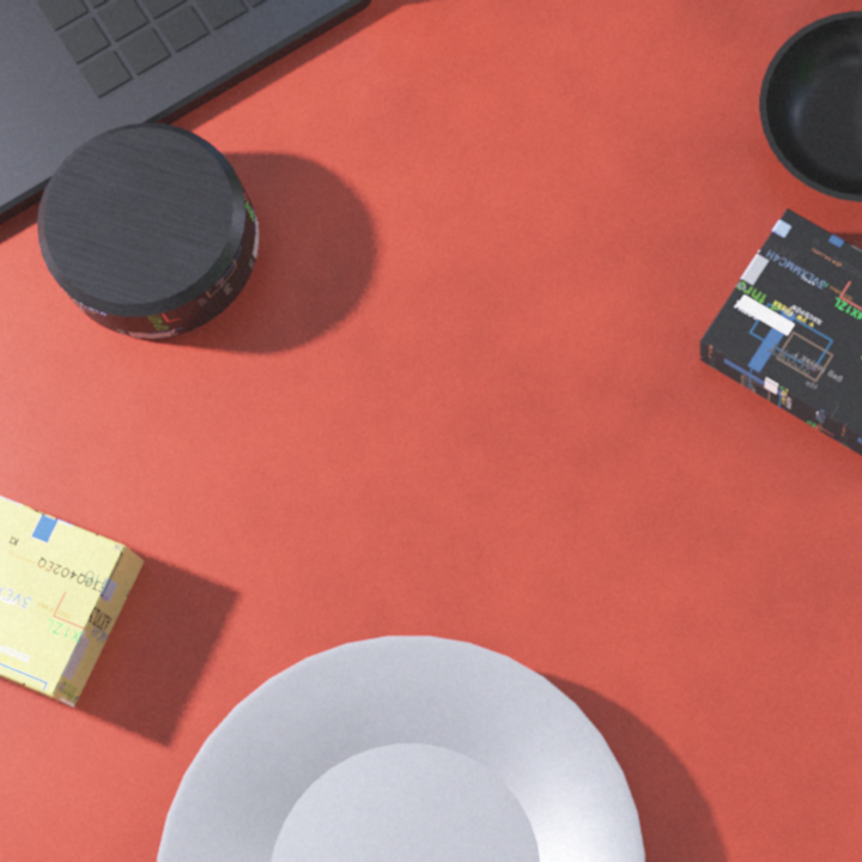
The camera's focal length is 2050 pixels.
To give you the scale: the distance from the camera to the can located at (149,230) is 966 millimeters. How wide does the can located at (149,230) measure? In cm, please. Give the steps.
Depth ≈ 96.6 cm (as stated)
Endpoints: (63, 290), (234, 171)
Size in pixels = √((234 - 63)² + (290 - 171)²) = 208 px
Physical size = depth · size in pixels / focal length = 96.6 · 208 / 2050 = 9.8 cm
